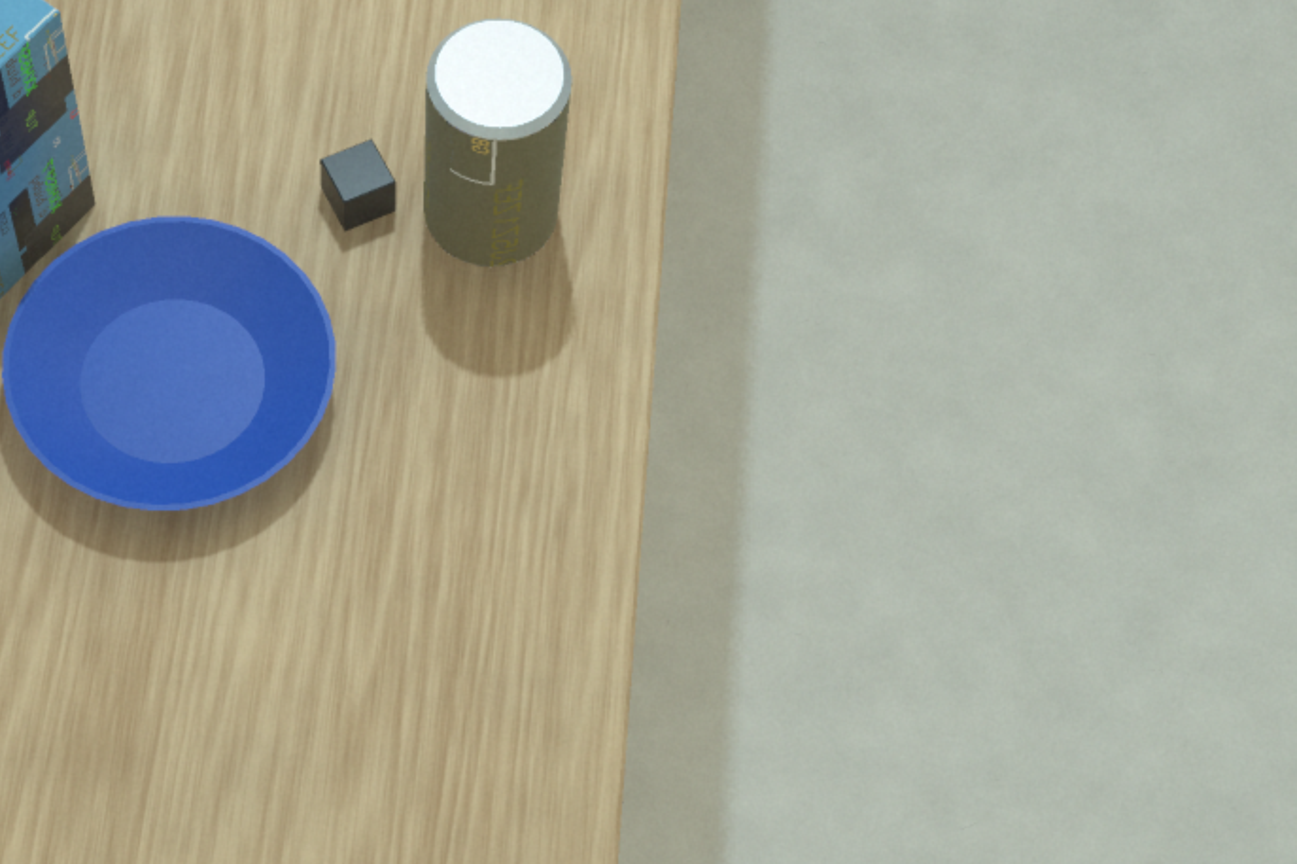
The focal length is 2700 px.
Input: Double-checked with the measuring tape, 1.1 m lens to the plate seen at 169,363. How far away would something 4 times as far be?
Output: 4.4 m
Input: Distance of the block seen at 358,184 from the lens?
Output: 1.12 m
